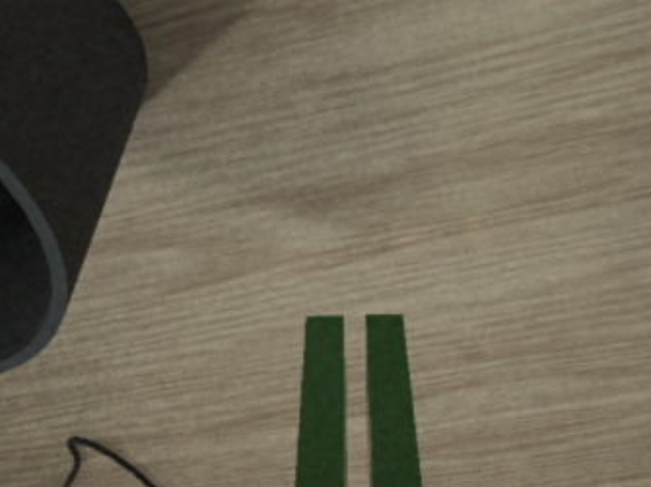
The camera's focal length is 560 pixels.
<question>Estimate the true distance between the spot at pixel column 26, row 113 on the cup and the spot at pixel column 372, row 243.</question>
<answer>About 0.156 m</answer>
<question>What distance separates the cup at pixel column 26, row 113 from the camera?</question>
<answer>About 0.116 m</answer>
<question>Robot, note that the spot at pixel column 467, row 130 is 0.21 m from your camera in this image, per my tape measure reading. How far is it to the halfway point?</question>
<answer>0.105 m</answer>
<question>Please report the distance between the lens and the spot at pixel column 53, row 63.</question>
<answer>About 0.132 m</answer>
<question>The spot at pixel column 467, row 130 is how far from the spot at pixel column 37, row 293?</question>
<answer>About 0.152 m</answer>
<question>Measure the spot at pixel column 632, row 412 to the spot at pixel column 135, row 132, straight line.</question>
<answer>About 0.297 m</answer>
